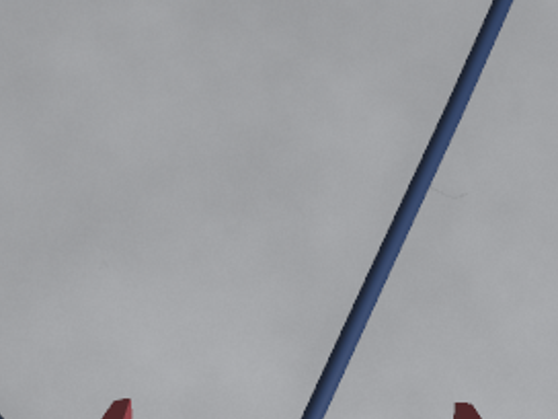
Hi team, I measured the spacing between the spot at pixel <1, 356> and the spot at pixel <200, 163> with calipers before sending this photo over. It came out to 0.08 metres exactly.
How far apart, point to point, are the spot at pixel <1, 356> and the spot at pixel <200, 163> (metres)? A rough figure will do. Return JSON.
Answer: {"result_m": 0.08}
